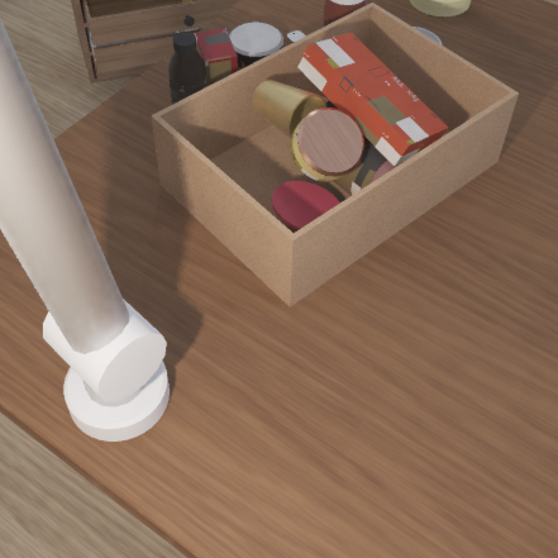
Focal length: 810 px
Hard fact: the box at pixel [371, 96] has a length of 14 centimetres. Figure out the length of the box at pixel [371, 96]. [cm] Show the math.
Actual size = 14.0 cm (given)
No estimate is needed, so the answer is 14.0 cm.
